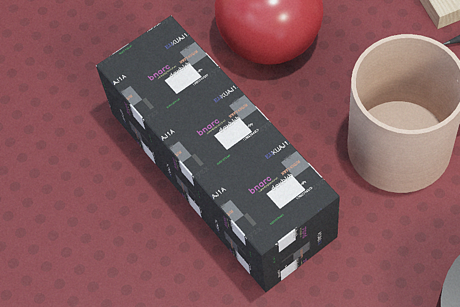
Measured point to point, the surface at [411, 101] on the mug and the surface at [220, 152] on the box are 17 cm apart.
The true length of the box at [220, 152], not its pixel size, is 20 cm.
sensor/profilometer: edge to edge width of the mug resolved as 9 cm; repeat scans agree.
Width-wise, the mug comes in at 9 cm.
